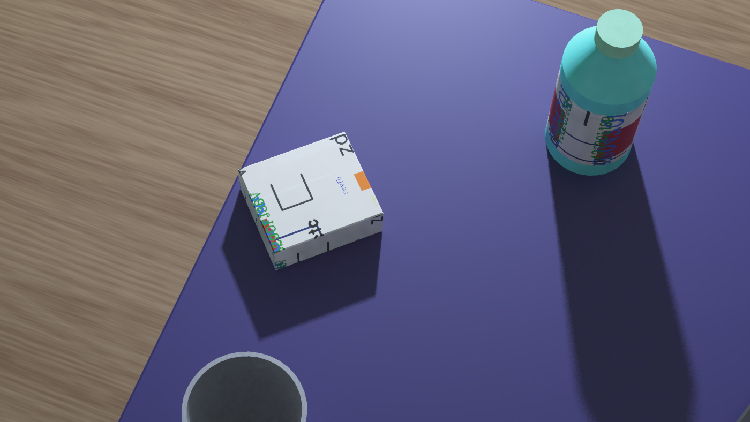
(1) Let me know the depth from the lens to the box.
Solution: 103.8 centimeters
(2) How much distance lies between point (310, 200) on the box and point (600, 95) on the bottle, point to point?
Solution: 21.1 centimeters
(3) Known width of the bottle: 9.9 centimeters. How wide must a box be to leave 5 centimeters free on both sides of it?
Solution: 19.9 centimeters
